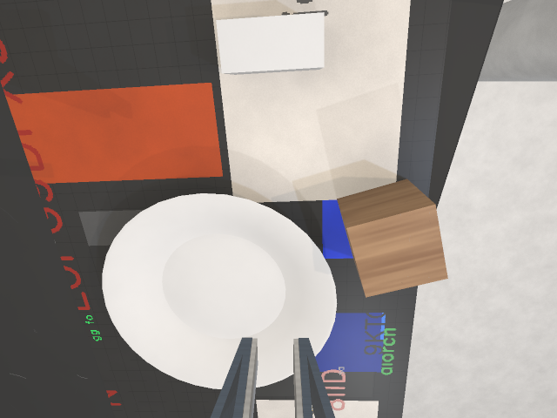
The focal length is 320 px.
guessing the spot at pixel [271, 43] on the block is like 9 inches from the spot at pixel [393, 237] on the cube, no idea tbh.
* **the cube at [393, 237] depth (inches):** 8
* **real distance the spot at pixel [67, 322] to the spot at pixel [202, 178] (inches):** 8
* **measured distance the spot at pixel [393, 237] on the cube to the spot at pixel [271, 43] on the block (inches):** 5
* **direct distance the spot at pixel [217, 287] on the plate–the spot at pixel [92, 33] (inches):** 8
